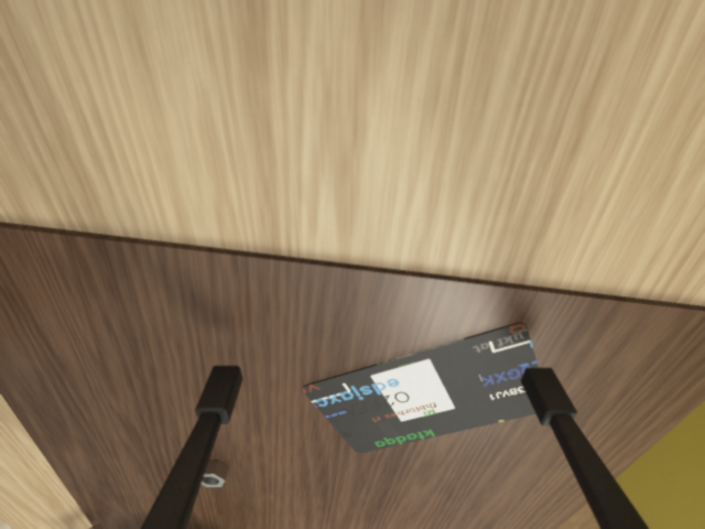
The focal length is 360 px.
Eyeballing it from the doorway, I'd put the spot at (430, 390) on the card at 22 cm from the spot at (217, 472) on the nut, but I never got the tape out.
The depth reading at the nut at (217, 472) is 17 cm.
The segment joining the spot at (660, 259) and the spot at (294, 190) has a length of 11 cm.
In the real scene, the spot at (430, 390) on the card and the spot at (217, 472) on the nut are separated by 11 cm, point to point.
